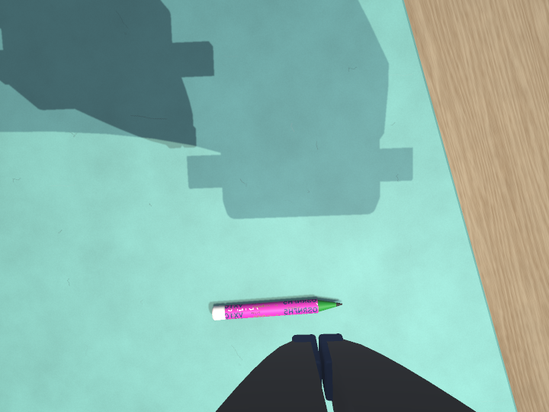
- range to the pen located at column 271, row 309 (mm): 318
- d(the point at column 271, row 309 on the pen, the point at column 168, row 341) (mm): 86
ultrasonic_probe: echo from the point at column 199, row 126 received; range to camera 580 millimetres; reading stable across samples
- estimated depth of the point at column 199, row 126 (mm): 580
